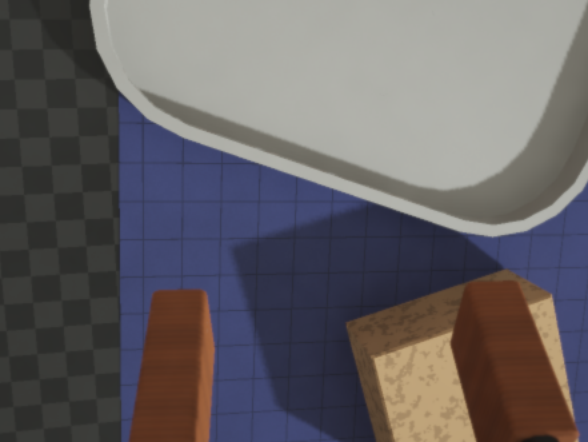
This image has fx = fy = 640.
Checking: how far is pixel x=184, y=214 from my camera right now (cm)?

approximately 21.4 centimeters

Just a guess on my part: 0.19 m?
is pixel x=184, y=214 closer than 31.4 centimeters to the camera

yes

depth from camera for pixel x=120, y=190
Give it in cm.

approximately 20.8 centimeters

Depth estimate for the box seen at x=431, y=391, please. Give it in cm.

approximately 21.5 centimeters

